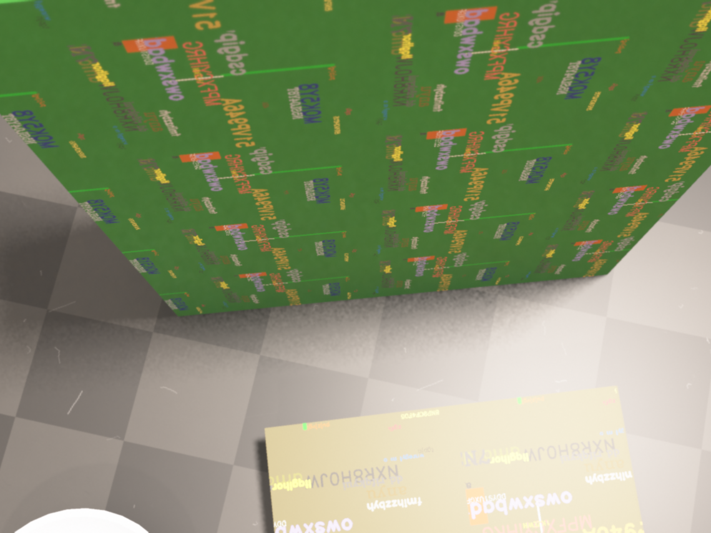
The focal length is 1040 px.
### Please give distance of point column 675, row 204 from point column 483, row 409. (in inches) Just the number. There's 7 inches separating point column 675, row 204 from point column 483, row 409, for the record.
7

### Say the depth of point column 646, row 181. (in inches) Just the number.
17

